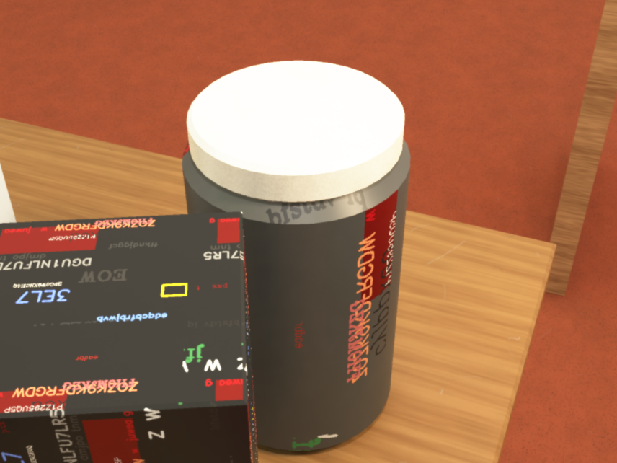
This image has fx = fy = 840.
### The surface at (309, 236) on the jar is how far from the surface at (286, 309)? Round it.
Approx. 4 cm

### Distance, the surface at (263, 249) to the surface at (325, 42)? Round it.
Approx. 186 cm

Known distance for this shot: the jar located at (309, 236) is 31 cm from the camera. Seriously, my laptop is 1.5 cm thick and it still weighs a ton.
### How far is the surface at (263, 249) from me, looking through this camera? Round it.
Approx. 32 cm

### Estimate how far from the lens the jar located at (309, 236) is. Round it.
31 cm

